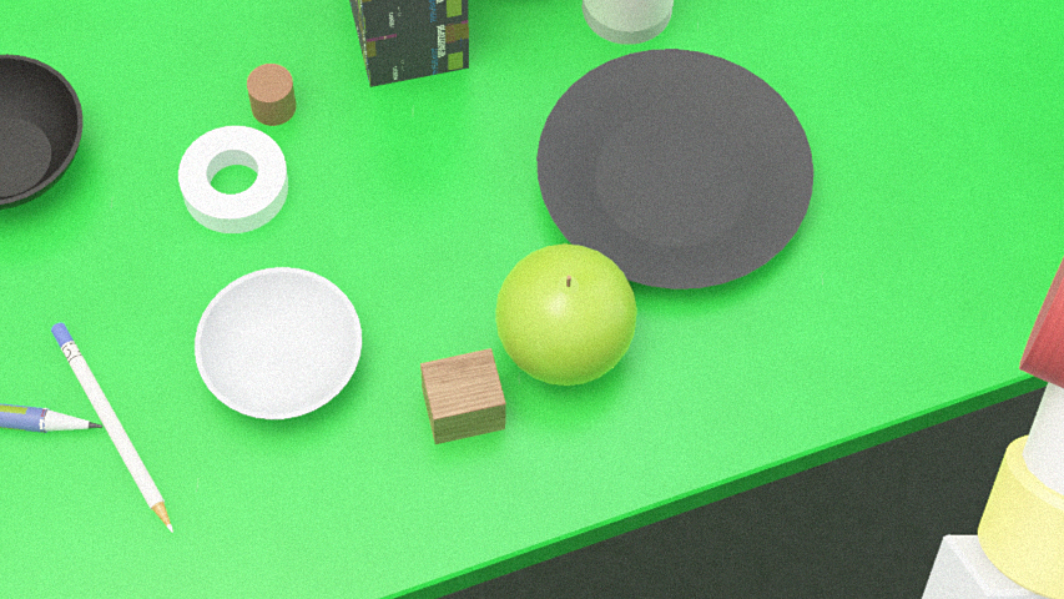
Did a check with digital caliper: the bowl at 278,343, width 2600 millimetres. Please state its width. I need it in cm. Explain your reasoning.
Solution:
2600 millimetres can't be right, so I'll go by the picture.
Depth ≈ 115.9 cm
Edges: (195, 343), (361, 343)
Span in the image = 361 - 195 = 166 px
Focal length ≈ 2010 px
Physical span = depth · span in the image / focal length = 115.9 · 166 / 2010 = 9.6 cm
